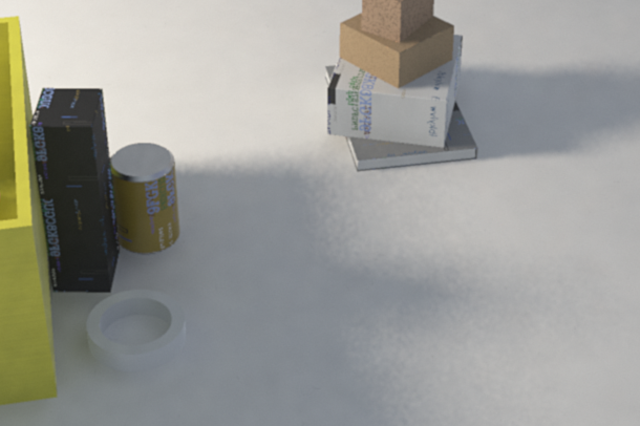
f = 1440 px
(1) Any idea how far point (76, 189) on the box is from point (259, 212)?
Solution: Roughly 27cm in a straight line.
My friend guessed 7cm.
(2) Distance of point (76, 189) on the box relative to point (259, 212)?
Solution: I'd say 27cm.
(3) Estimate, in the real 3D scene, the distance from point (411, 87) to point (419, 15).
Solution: Close to 9cm.
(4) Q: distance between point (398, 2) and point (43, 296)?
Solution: Approximately 58cm.
